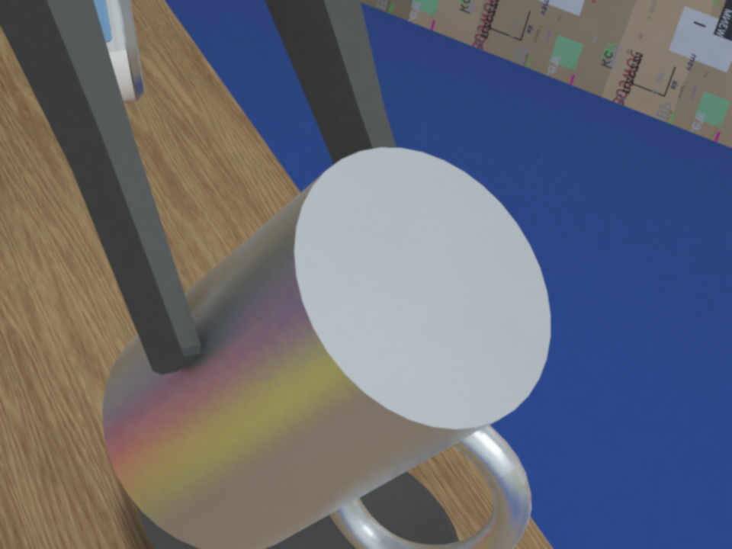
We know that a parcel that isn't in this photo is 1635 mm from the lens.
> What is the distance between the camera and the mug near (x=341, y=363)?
The depth of the mug near (x=341, y=363) is 397 mm.
